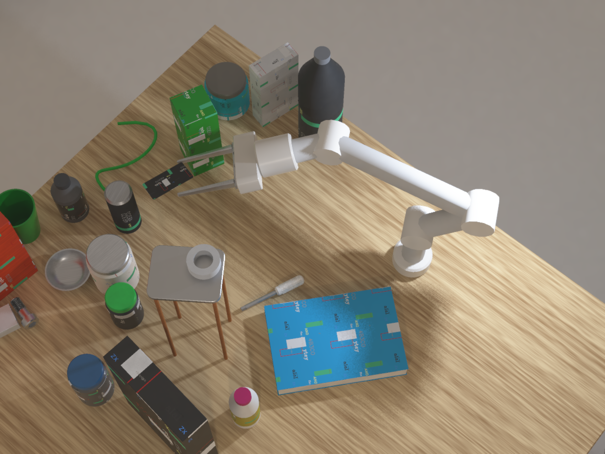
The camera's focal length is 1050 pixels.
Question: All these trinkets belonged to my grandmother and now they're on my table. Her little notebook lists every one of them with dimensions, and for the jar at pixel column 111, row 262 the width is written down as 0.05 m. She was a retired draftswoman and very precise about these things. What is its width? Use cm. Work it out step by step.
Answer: Real span = 5.0 cm (as stated)
So the width is 5.0 cm.
